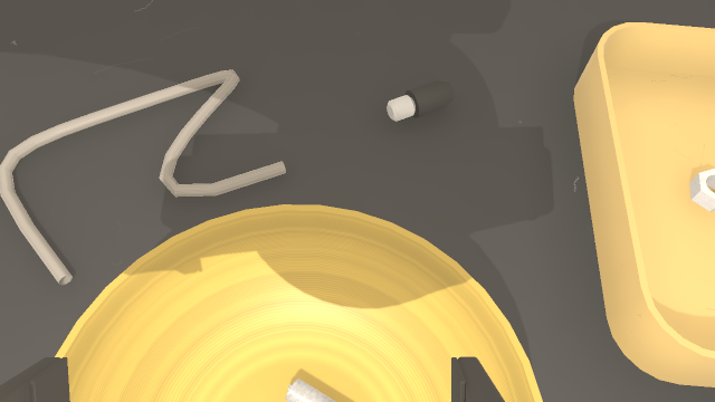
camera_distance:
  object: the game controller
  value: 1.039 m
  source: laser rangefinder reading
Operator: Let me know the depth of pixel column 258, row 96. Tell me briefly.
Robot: Pixel column 258, row 96 sits 0.359 m from the camera.
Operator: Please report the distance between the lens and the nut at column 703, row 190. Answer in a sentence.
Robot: The nut at column 703, row 190 has a depth from the camera of 0.324 m.
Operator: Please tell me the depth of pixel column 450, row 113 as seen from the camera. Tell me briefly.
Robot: Pixel column 450, row 113 is at a depth of 0.36 m.
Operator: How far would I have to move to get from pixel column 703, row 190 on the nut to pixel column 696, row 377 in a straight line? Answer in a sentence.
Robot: Measured in 3D, the distance from pixel column 703, row 190 on the nut to pixel column 696, row 377 is 0.104 m.
